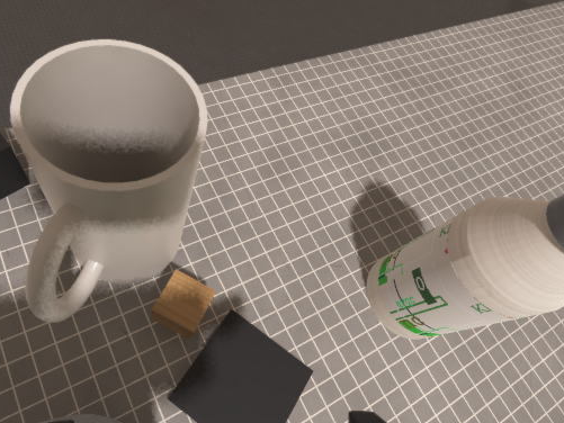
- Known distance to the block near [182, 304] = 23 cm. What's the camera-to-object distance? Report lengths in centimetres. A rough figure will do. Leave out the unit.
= 23
